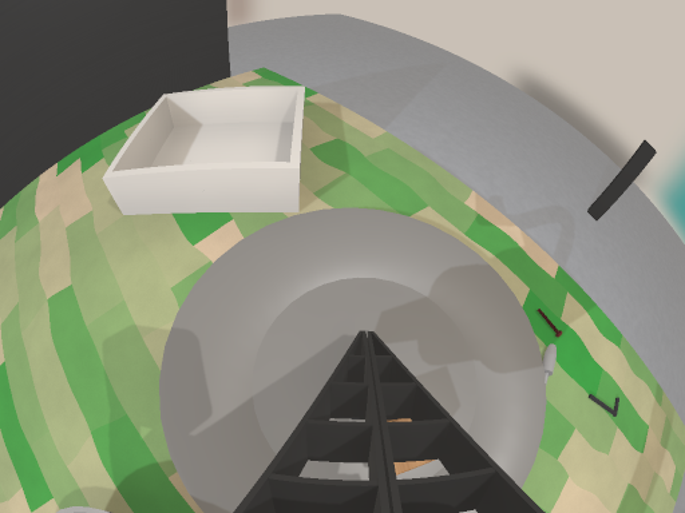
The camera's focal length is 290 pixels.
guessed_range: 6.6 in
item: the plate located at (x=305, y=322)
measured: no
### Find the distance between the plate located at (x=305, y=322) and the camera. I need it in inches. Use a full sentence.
Relative to the camera, the plate located at (x=305, y=322) sits at a depth of 5.9 in.

